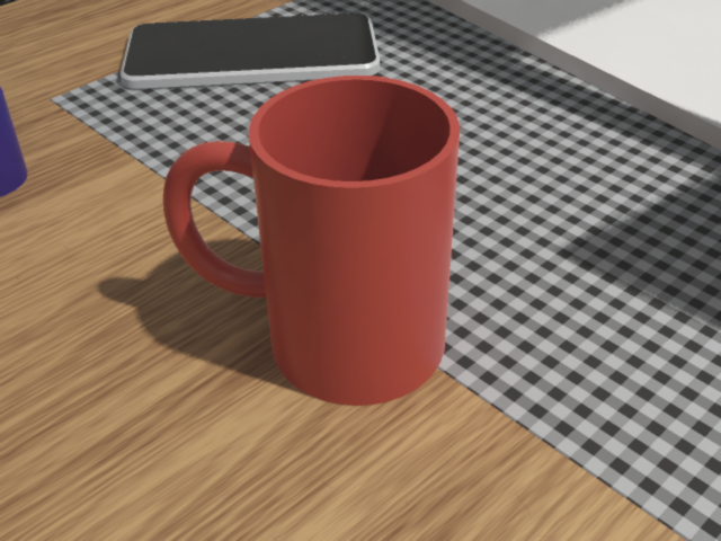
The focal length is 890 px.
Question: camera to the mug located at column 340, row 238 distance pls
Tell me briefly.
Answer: Maybe 26.7 centimeters.

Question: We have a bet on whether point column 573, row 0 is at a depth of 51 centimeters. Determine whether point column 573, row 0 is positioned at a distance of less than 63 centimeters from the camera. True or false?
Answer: True.

